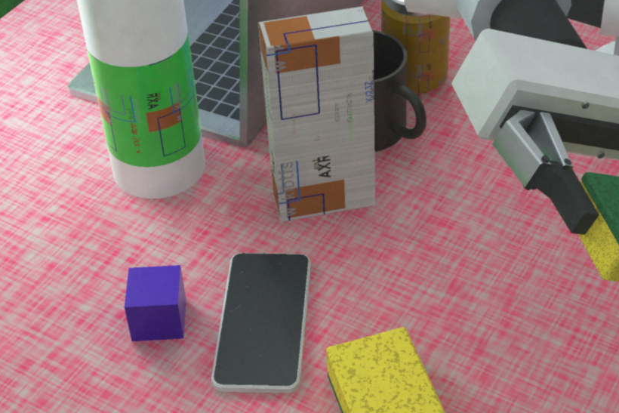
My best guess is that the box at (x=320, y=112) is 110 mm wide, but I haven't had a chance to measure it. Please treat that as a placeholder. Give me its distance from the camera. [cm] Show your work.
Physical size ≈ 9.3 cm
Opposite edges: (266, 119), (374, 109)
Size in the image = sqrt((374 - 266)^2 + (119 - 109)^2) = 108 px
Focal length ≈ 1220 px
Distance from the camera = focal length * physical size / size in the image = 1220 * 9.3 / 108 = 105.1 cm
